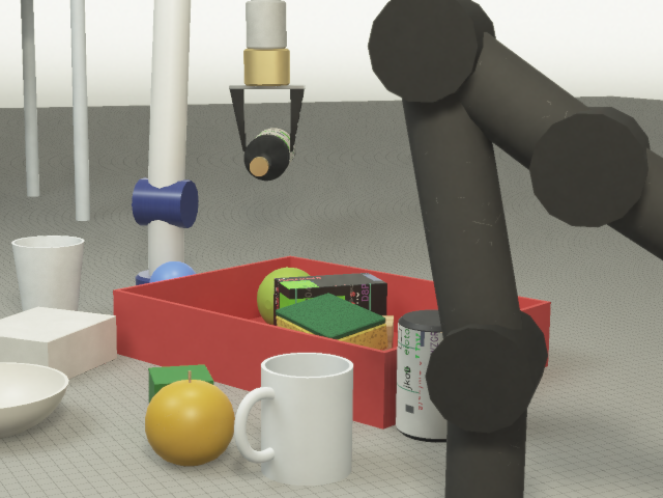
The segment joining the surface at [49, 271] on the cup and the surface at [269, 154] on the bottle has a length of 0.609 m.
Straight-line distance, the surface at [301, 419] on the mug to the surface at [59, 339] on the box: 0.387 m.
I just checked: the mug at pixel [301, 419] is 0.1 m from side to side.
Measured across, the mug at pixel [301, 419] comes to 0.1 m.
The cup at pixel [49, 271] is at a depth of 1.45 m.
